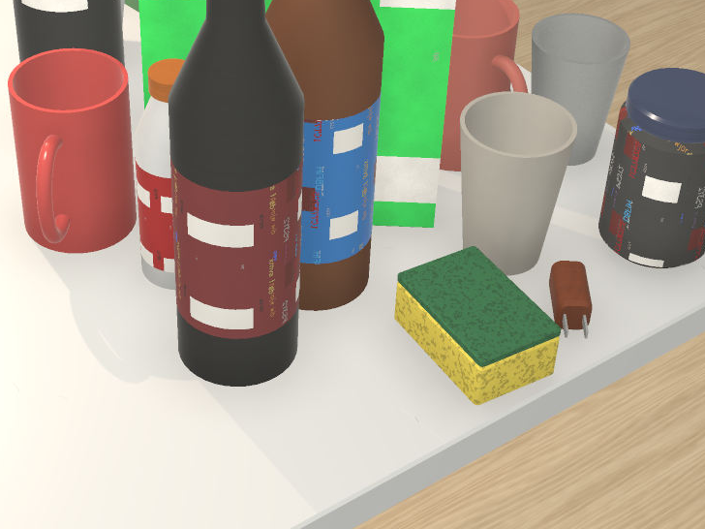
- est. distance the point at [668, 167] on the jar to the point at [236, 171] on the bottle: 12 inches.
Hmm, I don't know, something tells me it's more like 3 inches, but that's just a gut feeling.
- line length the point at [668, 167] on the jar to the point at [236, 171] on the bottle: 12 inches.
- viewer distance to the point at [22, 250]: 40 inches.
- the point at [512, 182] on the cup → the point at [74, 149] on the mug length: 11 inches.
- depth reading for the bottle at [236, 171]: 32 inches.
